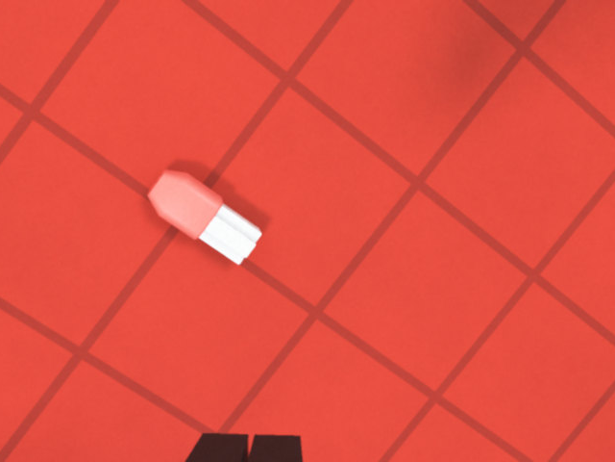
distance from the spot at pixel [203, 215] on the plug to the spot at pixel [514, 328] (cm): 11
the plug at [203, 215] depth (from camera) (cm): 23
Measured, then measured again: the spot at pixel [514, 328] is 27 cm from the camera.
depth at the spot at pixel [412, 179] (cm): 25
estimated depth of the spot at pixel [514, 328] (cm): 27
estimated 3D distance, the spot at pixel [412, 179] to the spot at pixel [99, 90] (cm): 10
